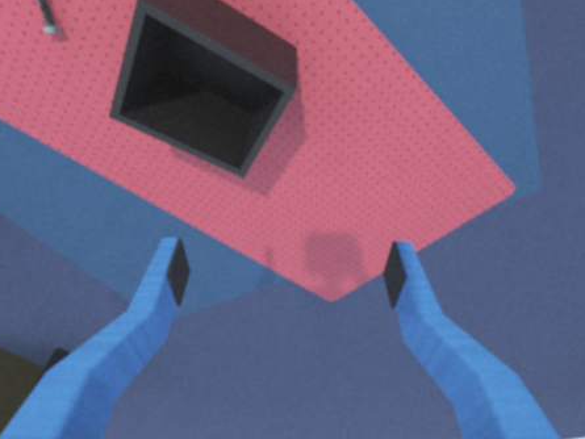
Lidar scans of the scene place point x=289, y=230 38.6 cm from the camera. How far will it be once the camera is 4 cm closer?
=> 34.6 cm.
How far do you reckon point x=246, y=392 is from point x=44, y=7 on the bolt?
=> ~276.7 cm.
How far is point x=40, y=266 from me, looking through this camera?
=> ~162.1 cm.
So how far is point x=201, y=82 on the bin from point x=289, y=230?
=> ~18.4 cm.
